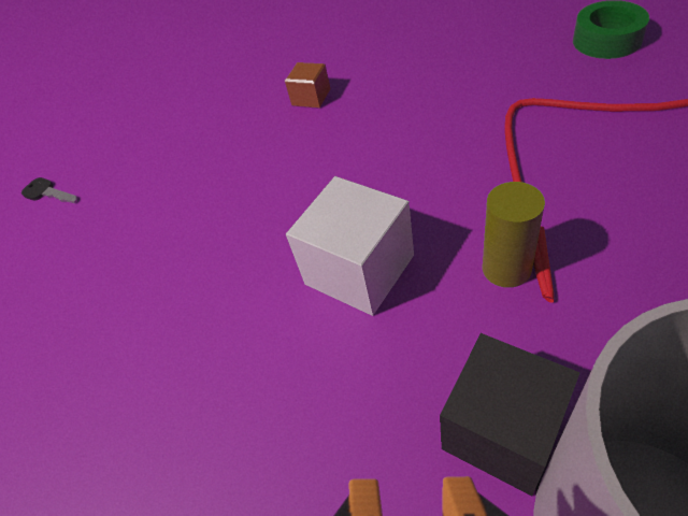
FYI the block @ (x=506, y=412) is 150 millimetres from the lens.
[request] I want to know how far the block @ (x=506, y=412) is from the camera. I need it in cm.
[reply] 15 cm.
